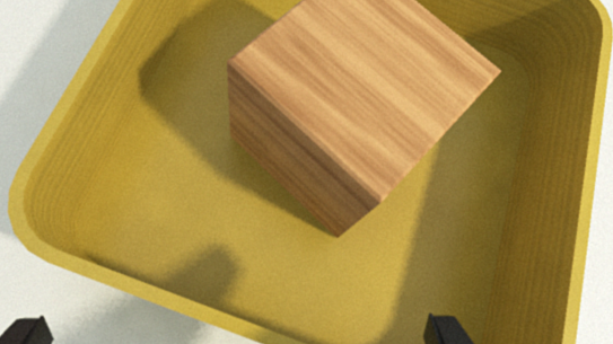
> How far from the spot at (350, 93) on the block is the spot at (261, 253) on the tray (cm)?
6.7cm
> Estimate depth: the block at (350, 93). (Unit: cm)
11.9cm
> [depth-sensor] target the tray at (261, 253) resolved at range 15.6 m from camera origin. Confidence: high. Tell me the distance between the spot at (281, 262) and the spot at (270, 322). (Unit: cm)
2cm
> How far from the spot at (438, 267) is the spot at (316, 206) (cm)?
5cm
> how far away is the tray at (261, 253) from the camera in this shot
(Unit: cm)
That 15.6 m doesn't fit this picture. I'd estimate 15.6cm.
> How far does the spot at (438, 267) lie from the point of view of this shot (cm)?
16.4cm
